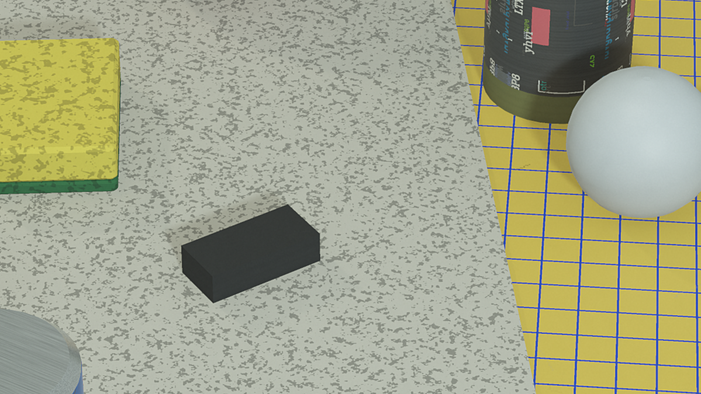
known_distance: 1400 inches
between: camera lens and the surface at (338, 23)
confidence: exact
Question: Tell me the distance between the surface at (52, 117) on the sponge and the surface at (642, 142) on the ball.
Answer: 10.4 inches.

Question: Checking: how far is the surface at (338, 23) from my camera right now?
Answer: I think there's been a mix-up: it looks like 55.8 inches, not 1400 inches.

